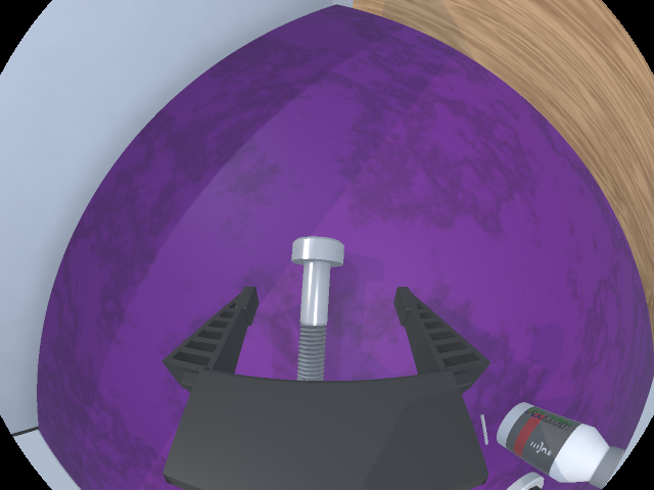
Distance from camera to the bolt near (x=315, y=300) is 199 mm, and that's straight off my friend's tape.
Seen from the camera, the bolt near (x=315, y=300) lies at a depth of 199 mm.
